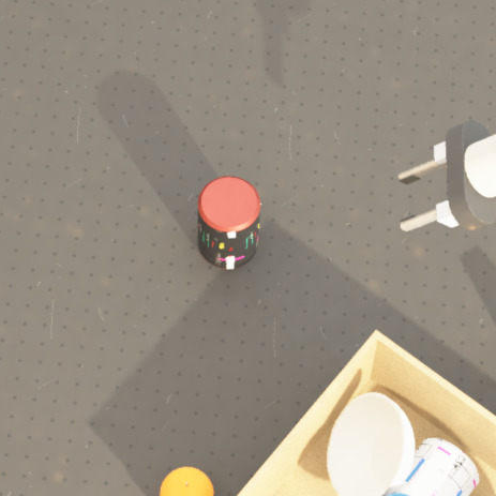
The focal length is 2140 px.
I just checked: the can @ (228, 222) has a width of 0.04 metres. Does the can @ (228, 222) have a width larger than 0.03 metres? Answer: Yes
